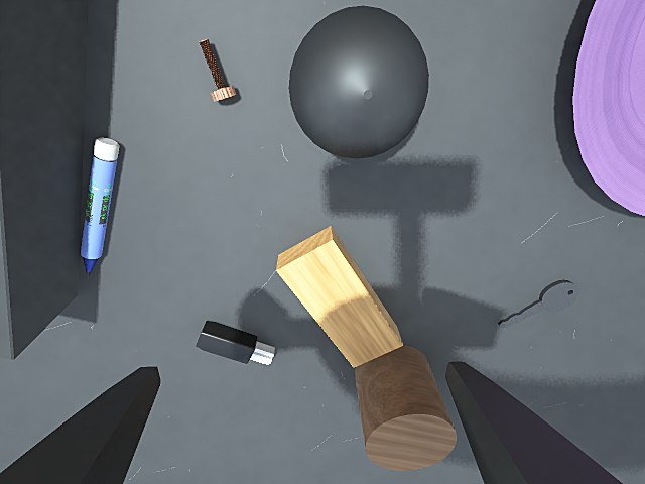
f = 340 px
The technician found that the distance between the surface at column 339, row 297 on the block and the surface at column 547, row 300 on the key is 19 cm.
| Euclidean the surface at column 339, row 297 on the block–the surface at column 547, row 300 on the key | 19 cm. |
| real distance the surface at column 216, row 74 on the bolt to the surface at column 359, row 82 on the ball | 10 cm. |
